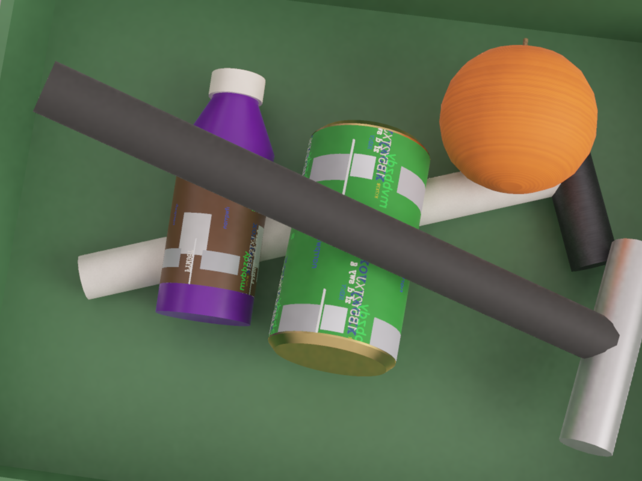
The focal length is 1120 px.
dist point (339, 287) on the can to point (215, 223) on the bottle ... 7.9 cm
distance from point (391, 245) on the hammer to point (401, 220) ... 3.9 cm
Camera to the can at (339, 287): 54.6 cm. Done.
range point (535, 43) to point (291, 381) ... 24 cm
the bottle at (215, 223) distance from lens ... 58 cm
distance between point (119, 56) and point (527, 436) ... 31.6 cm
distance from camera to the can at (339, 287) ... 54.6 cm
